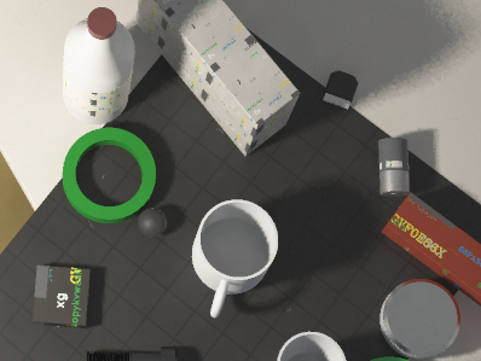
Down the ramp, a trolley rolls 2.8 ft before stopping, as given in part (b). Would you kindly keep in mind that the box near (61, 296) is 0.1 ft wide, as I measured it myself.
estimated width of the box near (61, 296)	0.1 ft.
